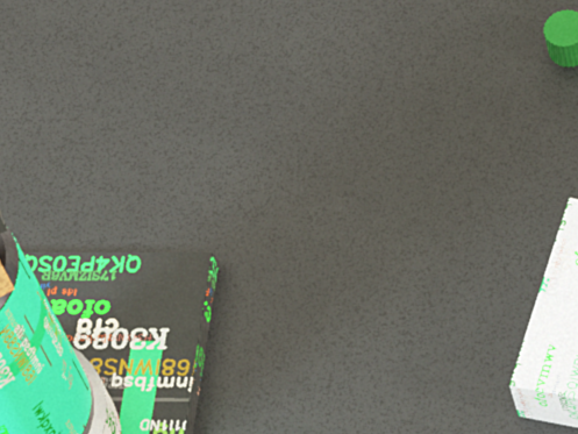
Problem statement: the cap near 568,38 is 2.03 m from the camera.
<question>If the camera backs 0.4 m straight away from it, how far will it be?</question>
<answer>2.43 m</answer>
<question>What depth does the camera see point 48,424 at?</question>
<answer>1.86 m</answer>
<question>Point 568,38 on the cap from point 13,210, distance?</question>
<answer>0.37 m</answer>
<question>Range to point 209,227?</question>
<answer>2.04 m</answer>
